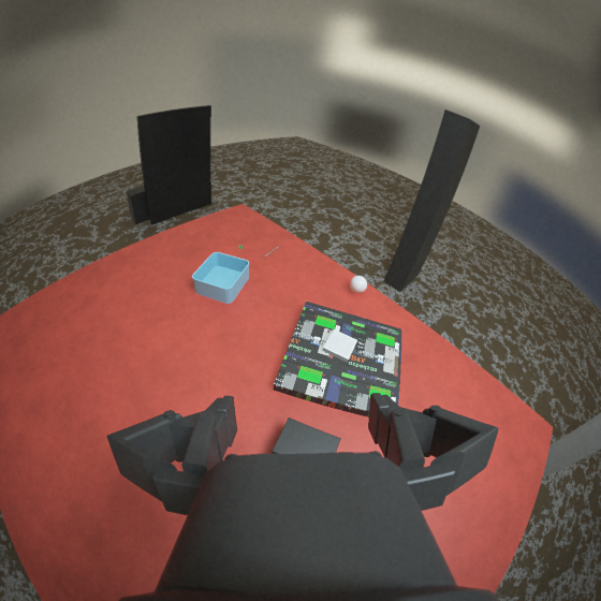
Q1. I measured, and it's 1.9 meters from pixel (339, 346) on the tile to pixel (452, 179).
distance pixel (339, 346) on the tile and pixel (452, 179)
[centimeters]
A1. 190 cm

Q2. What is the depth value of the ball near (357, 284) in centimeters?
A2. Roughly 76.1 cm

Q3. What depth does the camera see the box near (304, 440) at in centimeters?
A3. Roughly 42.8 cm

